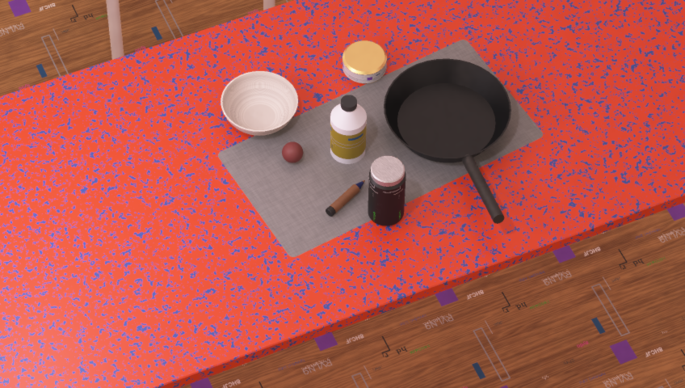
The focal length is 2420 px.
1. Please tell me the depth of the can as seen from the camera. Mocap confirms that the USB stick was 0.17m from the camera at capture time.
4.63m
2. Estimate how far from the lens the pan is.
4.6m
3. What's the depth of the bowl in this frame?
4.61m
